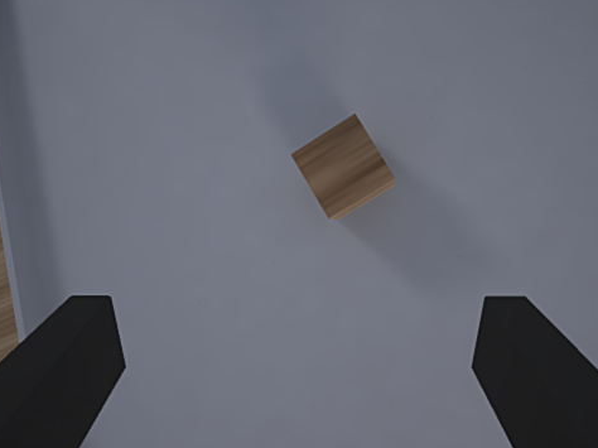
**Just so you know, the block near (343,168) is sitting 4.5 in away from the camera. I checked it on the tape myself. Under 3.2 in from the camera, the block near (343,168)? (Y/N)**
N

